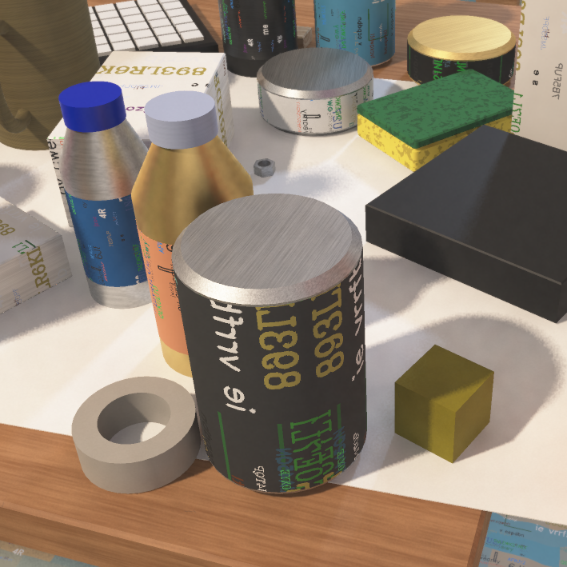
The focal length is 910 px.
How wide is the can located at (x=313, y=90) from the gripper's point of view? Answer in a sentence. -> The width across the can located at (x=313, y=90) works out to 82 mm.
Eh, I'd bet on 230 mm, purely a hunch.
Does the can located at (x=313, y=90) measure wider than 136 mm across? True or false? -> False
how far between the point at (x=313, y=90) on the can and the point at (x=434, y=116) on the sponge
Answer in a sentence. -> In the real scene, the point at (x=313, y=90) on the can and the point at (x=434, y=116) on the sponge are separated by 86 mm, point to point.
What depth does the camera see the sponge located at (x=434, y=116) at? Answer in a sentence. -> The camera is separated from the sponge located at (x=434, y=116) by 624 mm.
